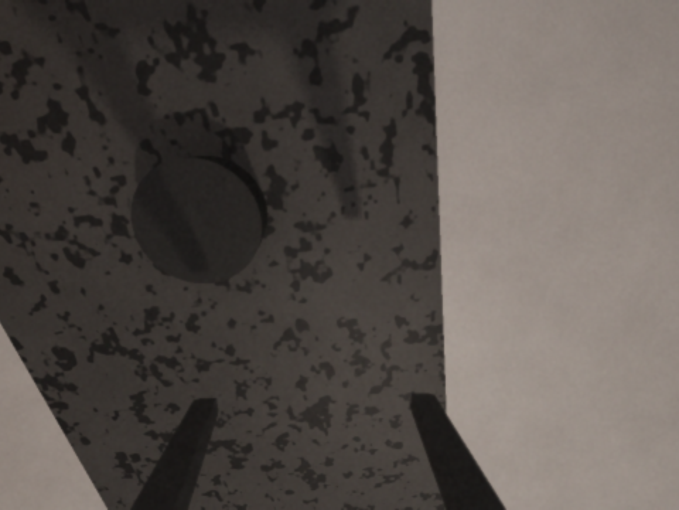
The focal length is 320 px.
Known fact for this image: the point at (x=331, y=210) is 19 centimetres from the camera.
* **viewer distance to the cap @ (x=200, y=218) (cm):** 16
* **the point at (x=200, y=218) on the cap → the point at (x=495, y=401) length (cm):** 25
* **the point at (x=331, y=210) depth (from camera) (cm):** 19
